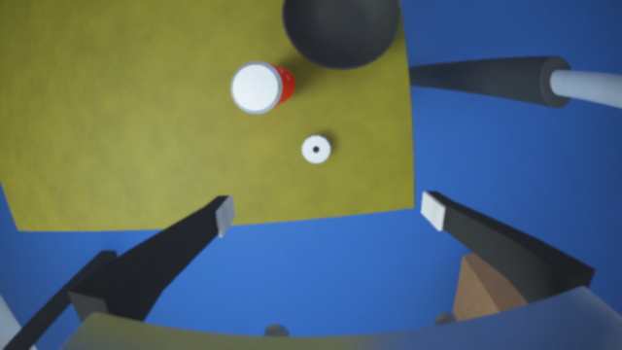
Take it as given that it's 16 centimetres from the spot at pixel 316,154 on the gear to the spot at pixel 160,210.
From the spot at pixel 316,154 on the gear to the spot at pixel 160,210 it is 16 centimetres.
